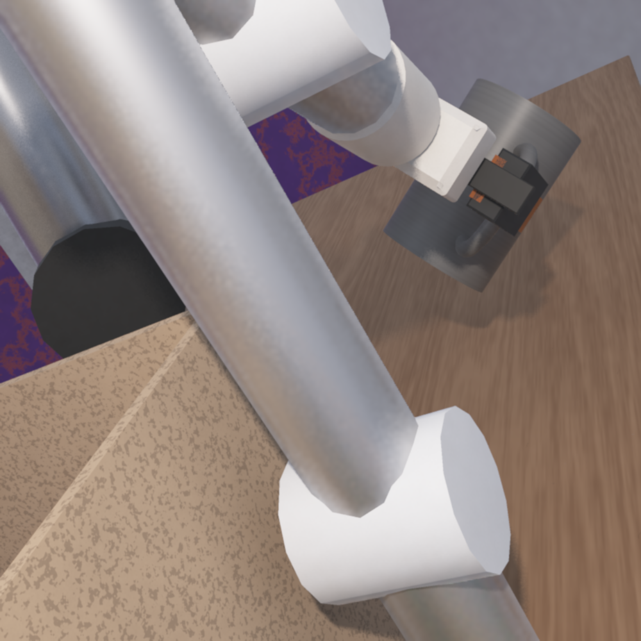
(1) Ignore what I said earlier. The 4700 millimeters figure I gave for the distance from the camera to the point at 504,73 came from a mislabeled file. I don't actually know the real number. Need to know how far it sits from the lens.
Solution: 3786 millimeters
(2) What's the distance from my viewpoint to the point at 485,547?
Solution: 265 millimeters
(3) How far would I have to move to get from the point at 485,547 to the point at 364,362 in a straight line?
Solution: 71 millimeters
